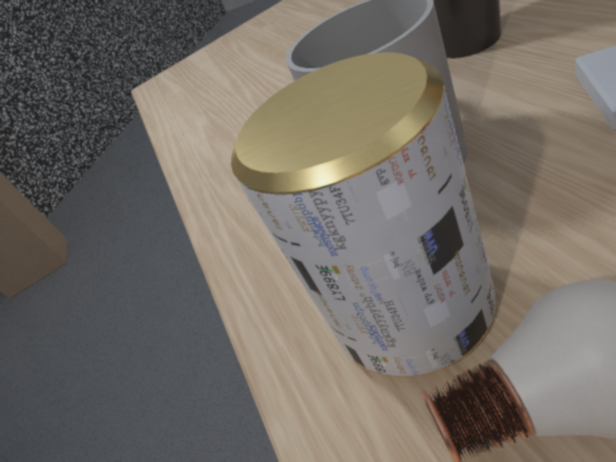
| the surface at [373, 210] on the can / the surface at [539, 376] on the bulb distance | 68 millimetres |
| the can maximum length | 125 millimetres |
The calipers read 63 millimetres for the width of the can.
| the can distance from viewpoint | 127 millimetres |
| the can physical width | 63 millimetres |
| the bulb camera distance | 128 millimetres |
